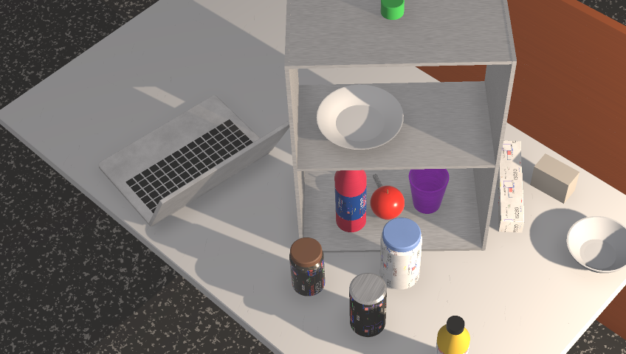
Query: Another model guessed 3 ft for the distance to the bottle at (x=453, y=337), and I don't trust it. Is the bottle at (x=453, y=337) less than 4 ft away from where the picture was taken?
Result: Nope
